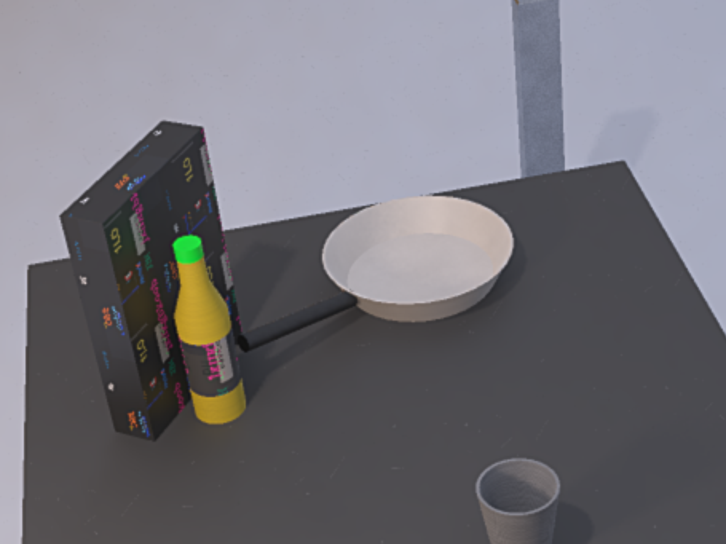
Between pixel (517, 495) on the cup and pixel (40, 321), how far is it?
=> 0.73 m
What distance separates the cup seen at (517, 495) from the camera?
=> 1.63 m
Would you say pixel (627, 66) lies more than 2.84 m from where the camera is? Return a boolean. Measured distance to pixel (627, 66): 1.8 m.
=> false
